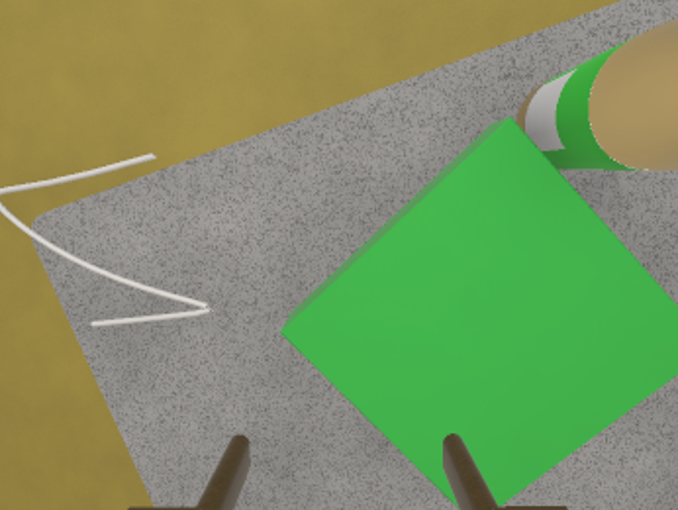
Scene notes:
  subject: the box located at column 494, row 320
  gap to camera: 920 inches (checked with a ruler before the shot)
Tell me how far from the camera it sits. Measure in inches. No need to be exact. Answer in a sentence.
About 9 inches, going by the photo. Is 920 inches a typo?
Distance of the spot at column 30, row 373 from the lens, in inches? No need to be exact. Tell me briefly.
Estimated at 11 inches.
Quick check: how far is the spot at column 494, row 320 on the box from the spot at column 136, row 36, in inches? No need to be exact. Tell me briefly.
I get 9 inches.
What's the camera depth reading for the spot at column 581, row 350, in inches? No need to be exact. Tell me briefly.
9 inches, roughly.
